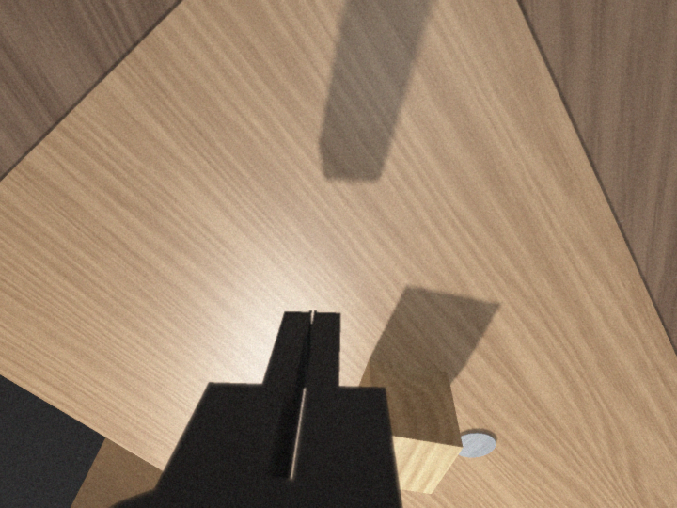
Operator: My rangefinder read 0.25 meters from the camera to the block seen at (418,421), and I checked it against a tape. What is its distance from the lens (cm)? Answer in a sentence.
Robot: That's 25 cm.
